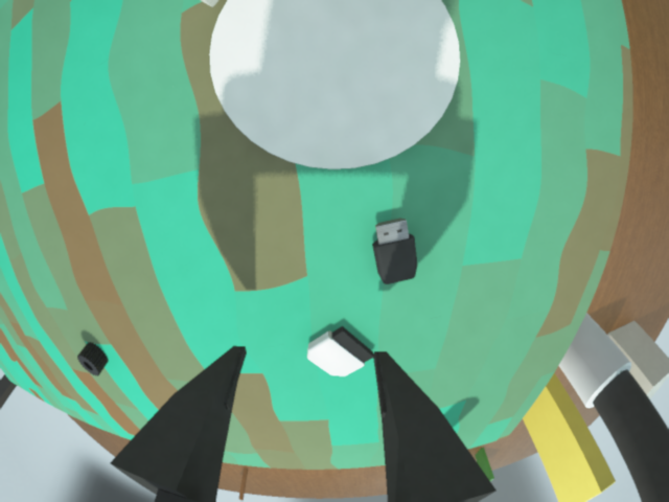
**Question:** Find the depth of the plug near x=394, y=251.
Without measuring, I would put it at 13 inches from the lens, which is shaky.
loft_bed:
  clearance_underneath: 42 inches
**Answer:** Roughly 5 inches.

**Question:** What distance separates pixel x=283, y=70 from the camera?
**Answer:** Roughly 4 inches.

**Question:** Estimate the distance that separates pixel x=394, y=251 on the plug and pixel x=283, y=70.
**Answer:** Roughly 4 inches.

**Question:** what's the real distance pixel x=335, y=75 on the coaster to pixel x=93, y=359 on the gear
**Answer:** Roughly 10 inches.

